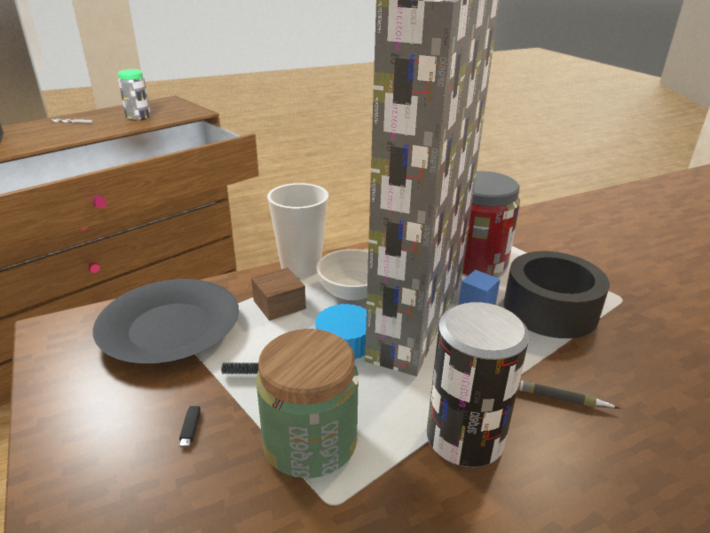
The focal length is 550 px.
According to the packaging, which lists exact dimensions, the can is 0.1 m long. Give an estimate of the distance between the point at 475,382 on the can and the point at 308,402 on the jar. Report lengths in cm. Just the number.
9.1
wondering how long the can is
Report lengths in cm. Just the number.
10
